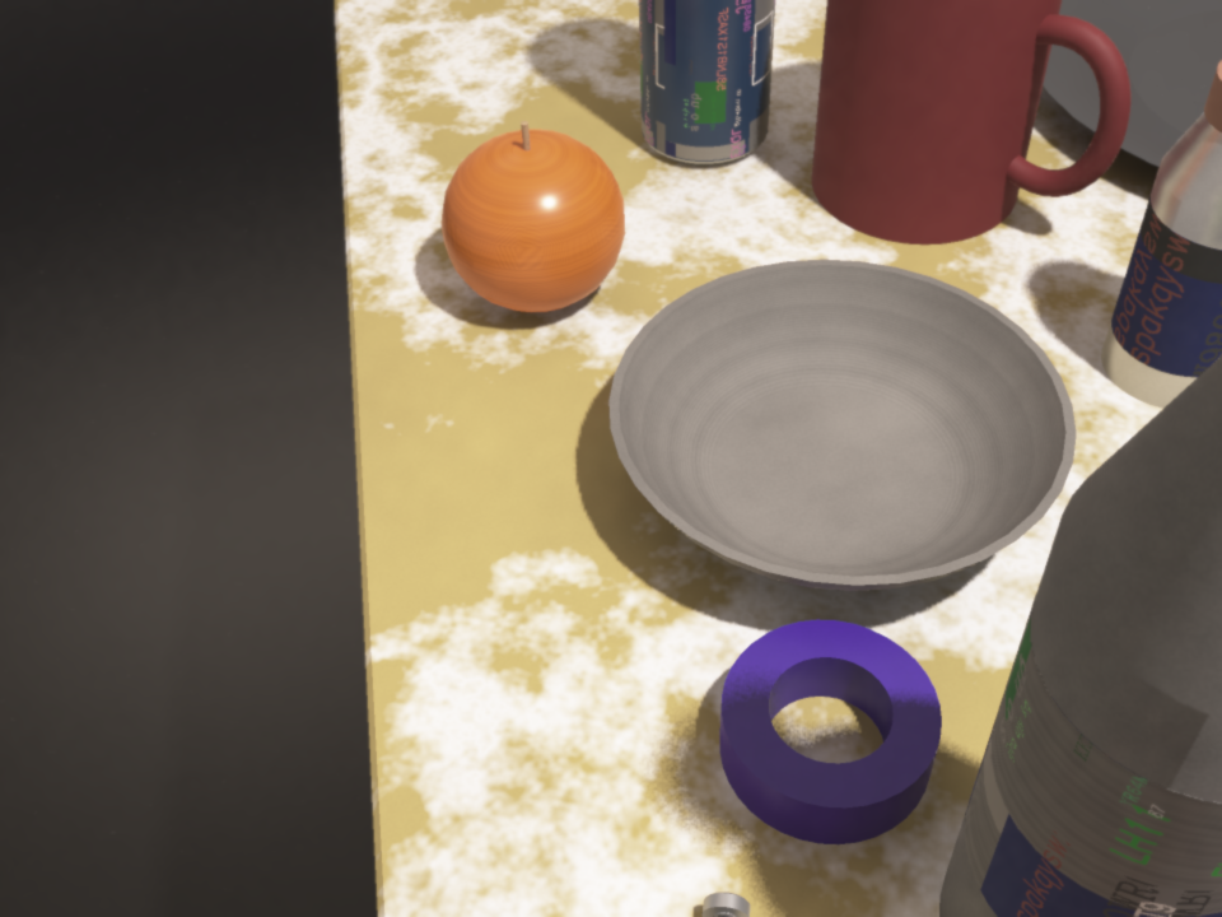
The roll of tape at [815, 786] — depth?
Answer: 32.7 centimetres
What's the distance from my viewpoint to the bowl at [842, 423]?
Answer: 43.4 centimetres
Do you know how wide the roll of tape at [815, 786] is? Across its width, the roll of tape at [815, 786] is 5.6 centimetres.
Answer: 5.6 centimetres
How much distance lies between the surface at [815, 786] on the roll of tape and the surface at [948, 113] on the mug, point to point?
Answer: 25.3 centimetres
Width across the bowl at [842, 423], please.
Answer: 13.8 centimetres
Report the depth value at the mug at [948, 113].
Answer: 46.5 centimetres
